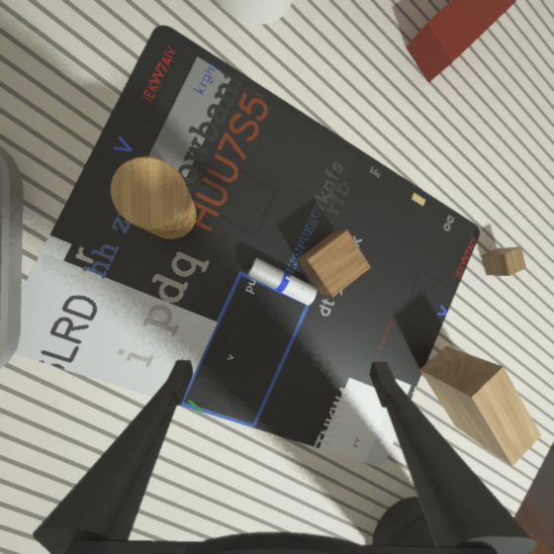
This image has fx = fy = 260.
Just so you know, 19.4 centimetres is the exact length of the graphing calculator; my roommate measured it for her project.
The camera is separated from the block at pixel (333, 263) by 22.6 centimetres.
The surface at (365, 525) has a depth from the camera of 28.4 centimetres.
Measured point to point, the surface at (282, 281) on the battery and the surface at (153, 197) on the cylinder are 12.1 centimetres apart.
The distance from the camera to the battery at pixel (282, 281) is 22.9 centimetres.
